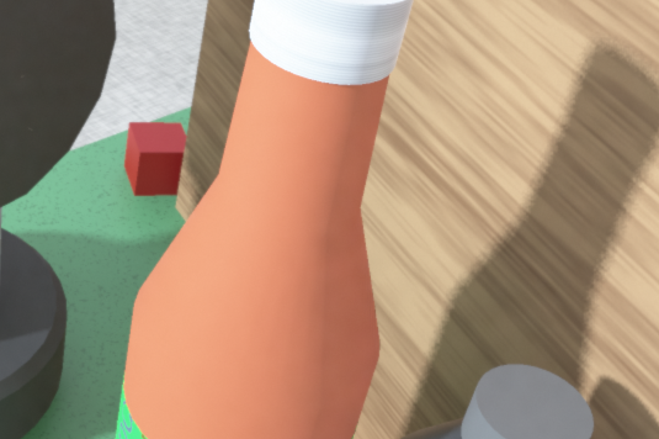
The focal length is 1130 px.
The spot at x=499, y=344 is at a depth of 13.6 in.
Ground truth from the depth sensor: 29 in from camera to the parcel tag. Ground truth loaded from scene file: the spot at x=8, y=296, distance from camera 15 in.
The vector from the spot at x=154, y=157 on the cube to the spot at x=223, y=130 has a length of 2.1 in.
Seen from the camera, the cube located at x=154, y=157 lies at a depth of 19.1 in.
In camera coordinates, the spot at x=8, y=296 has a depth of 15 in.
